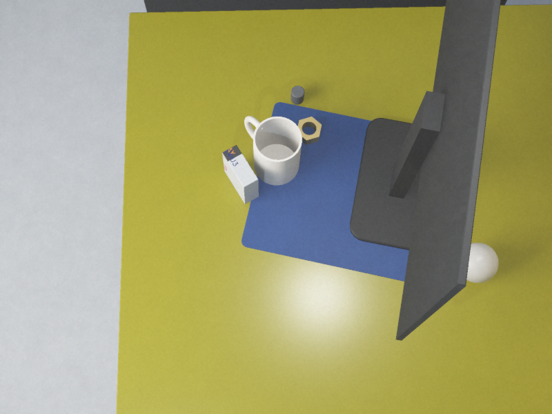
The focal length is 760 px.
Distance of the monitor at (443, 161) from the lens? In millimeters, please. about 920 mm
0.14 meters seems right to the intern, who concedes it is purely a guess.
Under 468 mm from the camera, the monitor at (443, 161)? no
